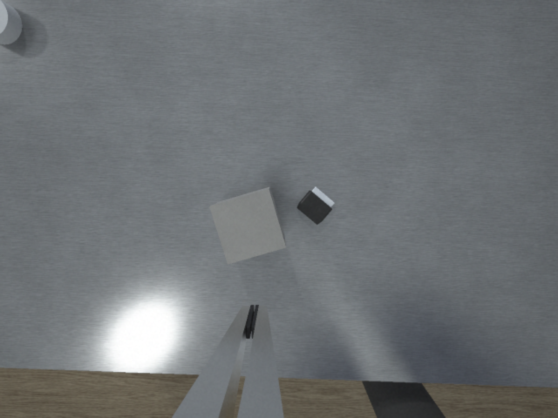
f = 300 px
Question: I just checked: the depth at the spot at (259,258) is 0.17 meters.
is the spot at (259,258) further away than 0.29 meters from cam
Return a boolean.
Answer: False

